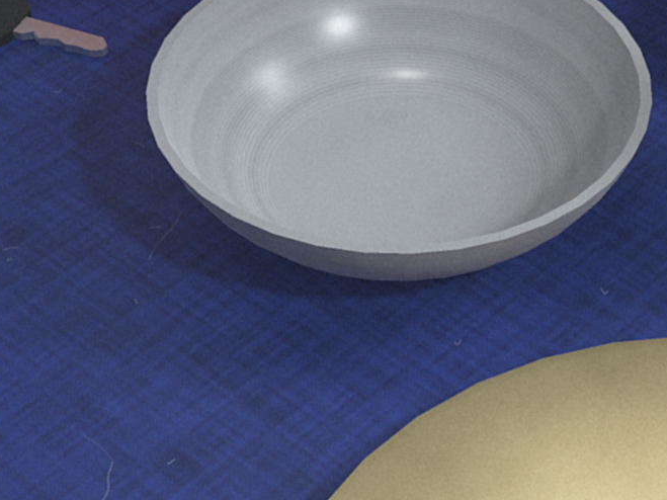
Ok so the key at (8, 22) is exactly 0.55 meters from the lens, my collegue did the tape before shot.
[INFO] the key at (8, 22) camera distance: 0.55 meters.
